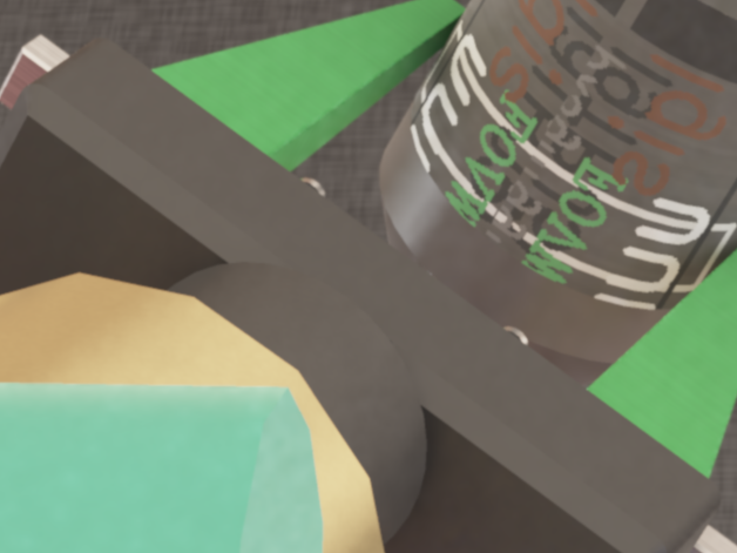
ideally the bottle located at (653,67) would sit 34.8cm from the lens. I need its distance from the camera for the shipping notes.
approx. 76.2cm

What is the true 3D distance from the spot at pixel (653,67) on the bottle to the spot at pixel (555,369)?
approx. 6.4cm

